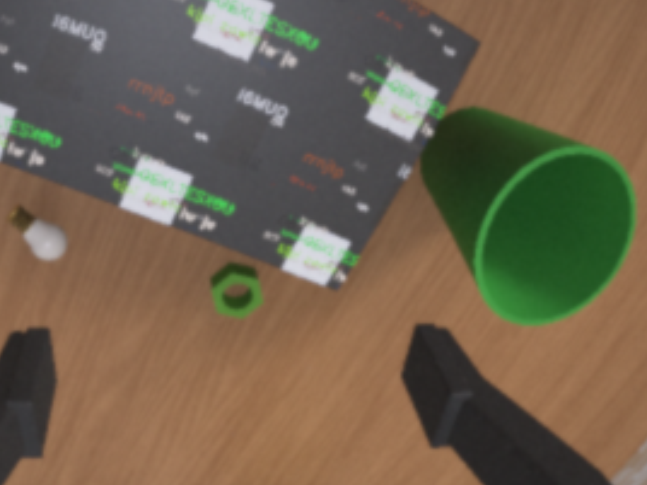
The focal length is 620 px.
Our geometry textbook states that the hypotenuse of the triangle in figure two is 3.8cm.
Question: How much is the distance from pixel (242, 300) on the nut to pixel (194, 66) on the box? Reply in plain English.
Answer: It's about 16.3cm.

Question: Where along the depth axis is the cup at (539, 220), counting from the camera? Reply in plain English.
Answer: Depth: 31.2cm.

